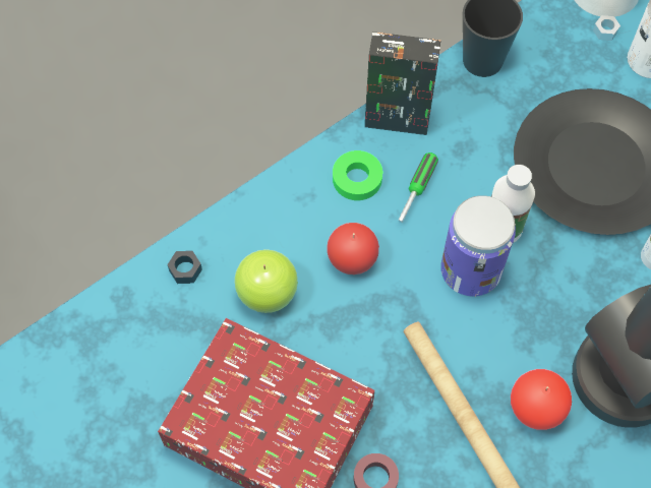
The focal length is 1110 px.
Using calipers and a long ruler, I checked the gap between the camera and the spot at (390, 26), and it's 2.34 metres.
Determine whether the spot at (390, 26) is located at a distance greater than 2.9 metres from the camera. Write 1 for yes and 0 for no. 0
